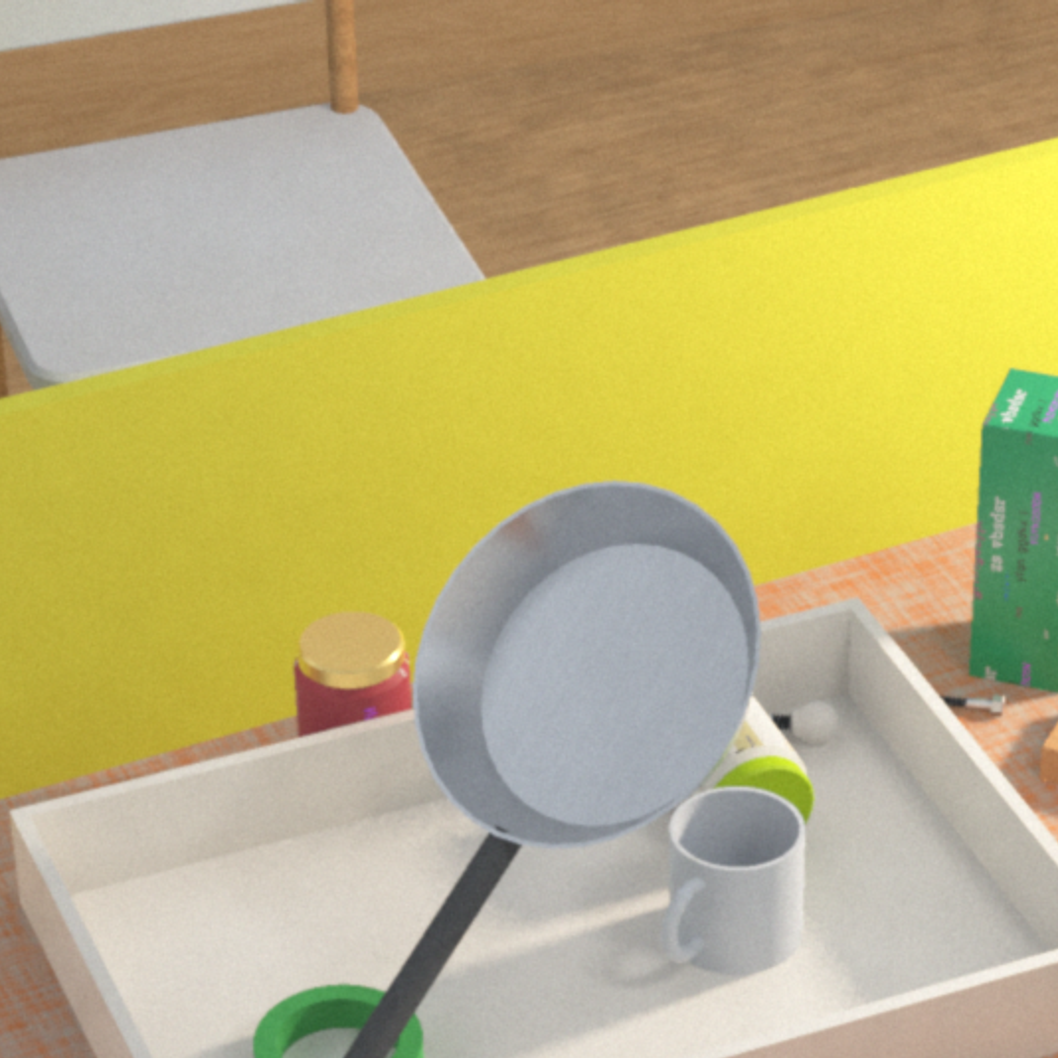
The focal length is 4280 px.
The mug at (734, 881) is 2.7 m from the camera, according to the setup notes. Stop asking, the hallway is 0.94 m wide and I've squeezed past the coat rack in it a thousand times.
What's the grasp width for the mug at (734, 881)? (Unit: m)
0.08 m
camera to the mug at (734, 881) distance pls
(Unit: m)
The depth is 2.7 m.
